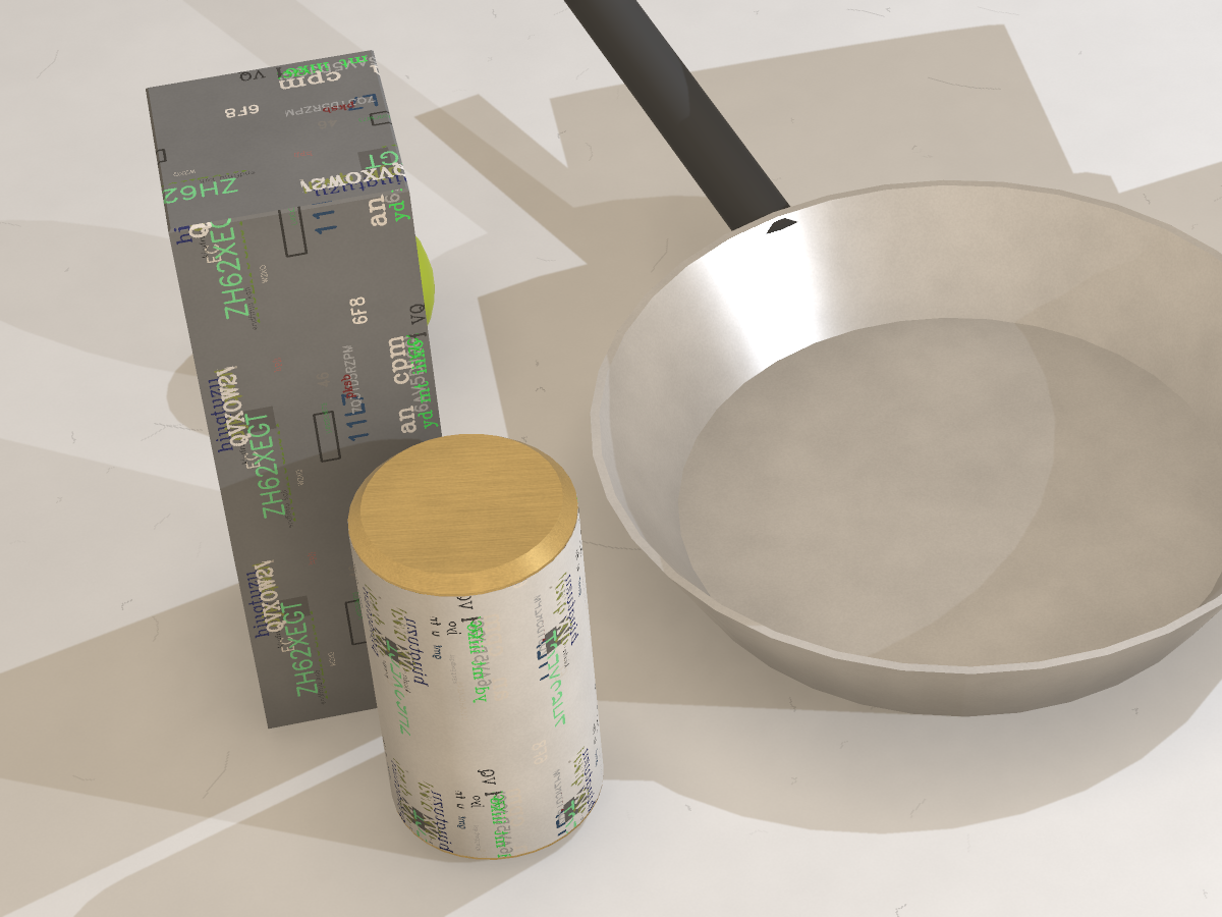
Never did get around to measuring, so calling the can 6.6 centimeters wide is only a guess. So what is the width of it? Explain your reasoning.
Depth: about 91.6 cm
Edge pixels: (369, 661), (589, 632)
Apparent span = sqrt((589 - 369)^2 + (661 - 632)^2) = 222 px
Focal length: about 3150 px
Physical span = depth * apparent span / focal length = 91.6 * 222 / 3150 = 6.5 cm
